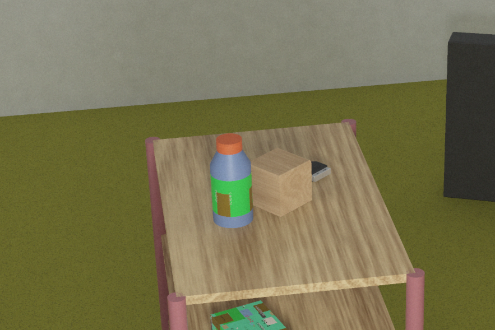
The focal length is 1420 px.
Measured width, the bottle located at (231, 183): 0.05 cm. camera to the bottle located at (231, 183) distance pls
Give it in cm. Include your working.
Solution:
0.05 cm can't be right, so I'll go by the picture.
Actual span ≈ 4.7 cm
Edge pixels: (211, 181), (251, 179)
Span in the image = √((251 − 211)² + (181 − 179)²) = 40 px
Distance from the camera = focal length × actual span ÷ span in the image = 1420 × 4.7 ÷ 40 = 166.8 cm
